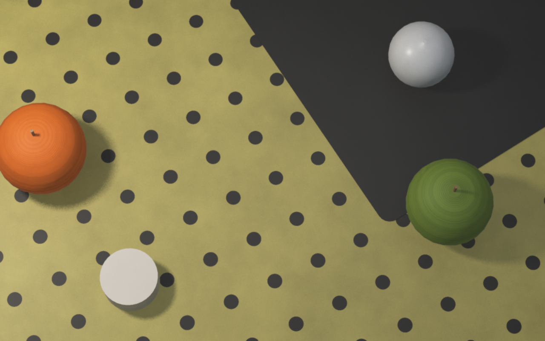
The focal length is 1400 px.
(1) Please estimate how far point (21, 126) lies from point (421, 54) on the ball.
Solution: A string stretched from point (421, 54) on the ball to point (21, 126) would measure 13.3 inches.
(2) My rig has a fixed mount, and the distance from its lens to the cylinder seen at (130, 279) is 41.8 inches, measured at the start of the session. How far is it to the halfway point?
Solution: That would be 20.9 inches.
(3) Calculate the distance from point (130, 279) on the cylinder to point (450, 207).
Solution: Point (130, 279) on the cylinder and point (450, 207) are 9.7 inches apart.
